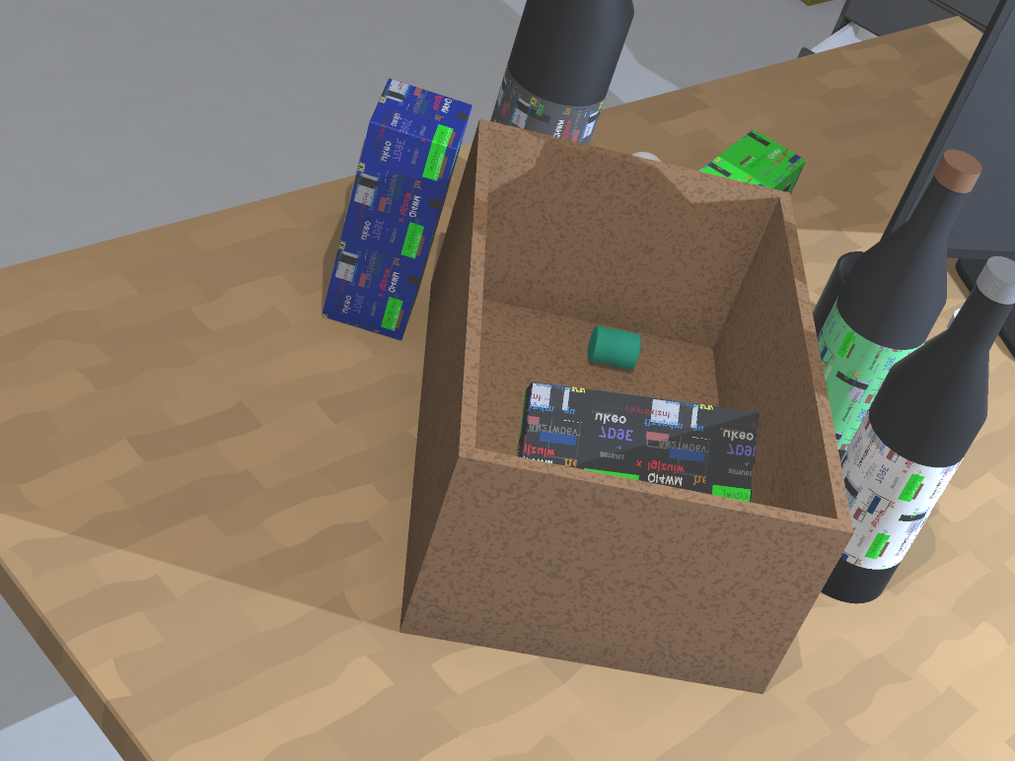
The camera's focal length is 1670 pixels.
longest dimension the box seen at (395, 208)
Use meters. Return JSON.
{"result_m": 0.2}
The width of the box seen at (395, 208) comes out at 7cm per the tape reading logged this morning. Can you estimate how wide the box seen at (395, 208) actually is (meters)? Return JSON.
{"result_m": 0.07}
